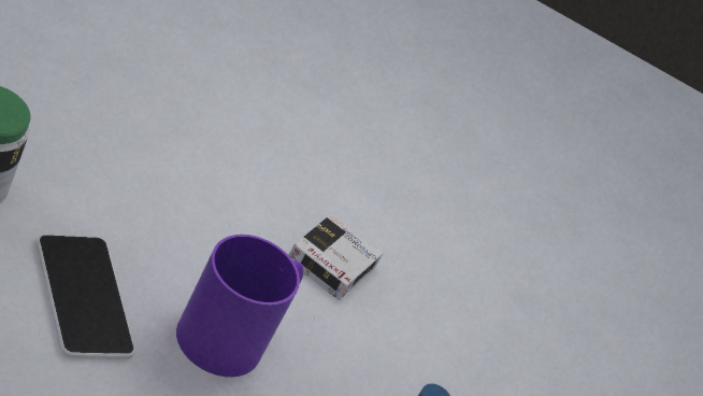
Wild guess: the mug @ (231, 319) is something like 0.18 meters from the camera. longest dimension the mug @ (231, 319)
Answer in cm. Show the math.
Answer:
Depth ≈ 175.4 cm
Endpoints: (205, 370), (269, 241)
Apparent size = √((269 - 205)² + (370 - 241)²) = 144 px
Focal length ≈ 1790 px
Physical size = depth · apparent size / focal length = 175.4 · 144 / 1790 = 14.1 cm
